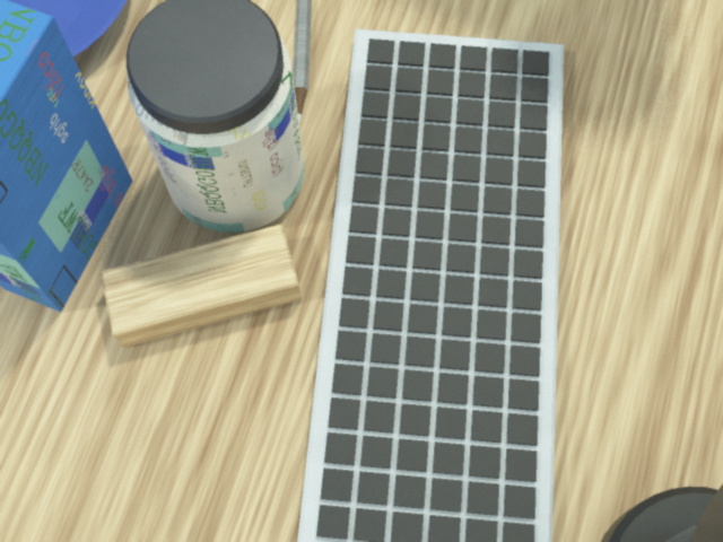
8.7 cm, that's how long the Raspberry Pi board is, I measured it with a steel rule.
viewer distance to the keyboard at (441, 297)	57 cm.
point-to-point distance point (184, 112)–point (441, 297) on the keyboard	18 cm.
